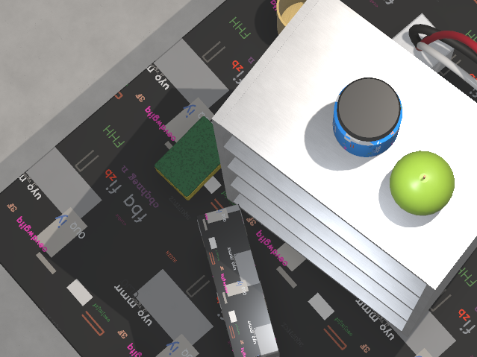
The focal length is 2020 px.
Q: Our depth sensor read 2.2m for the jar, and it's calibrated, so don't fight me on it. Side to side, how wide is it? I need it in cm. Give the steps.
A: Distance from the camera = 220.0 cm (given)
Opposite edges: (334, 113), (401, 121)
Span in the image = √((401 - 334)² + (121 - 113)²) = 67 px
Physical span = distance from the camera · span in the image / focal length = 220.0 · 67 / 2020 = 7.3 cm
